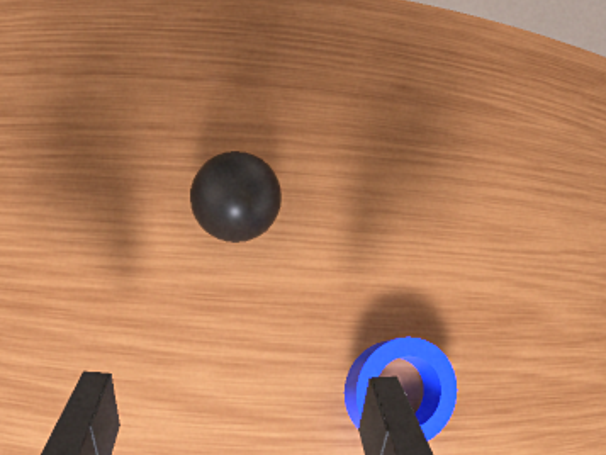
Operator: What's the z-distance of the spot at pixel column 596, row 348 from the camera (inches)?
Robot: 9.8 in.
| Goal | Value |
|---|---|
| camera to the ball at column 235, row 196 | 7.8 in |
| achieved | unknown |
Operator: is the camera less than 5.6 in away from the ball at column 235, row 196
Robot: No.
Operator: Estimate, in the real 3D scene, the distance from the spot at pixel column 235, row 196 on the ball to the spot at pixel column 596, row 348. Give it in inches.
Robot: 8.8 in.
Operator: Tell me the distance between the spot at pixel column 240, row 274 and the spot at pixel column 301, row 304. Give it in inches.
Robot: 1.2 in.
